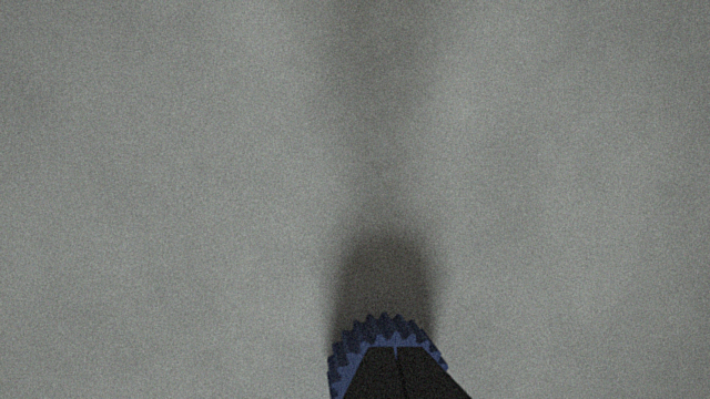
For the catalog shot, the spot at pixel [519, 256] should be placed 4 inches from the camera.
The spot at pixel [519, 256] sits 5.4 inches from the camera.
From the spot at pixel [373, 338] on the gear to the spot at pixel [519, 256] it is 2.3 inches.
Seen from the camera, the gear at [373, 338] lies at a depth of 4.6 inches.
